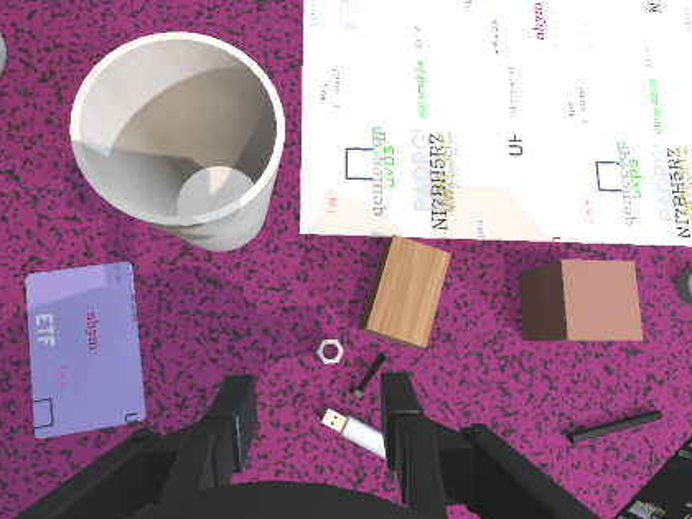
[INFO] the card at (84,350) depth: 0.221 m
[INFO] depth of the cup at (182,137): 0.213 m
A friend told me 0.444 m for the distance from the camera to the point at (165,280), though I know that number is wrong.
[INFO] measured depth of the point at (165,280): 0.234 m
